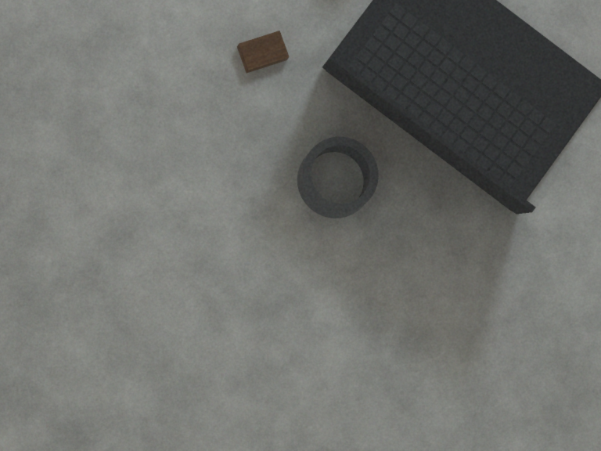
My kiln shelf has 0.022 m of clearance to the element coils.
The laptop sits 4.25 m from the camera.
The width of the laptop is 0.32 m.
